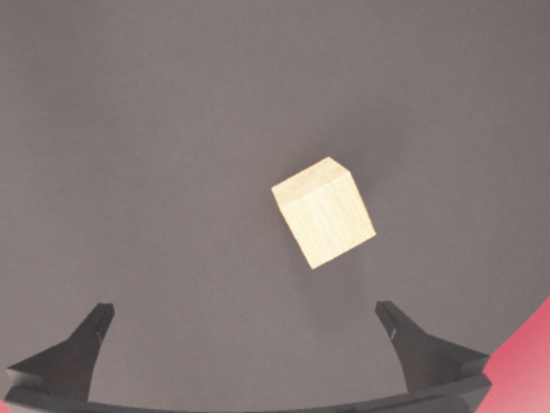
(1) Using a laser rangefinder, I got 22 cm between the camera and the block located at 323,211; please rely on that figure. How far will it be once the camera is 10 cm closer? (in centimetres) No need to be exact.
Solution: It works out to 12 cm.
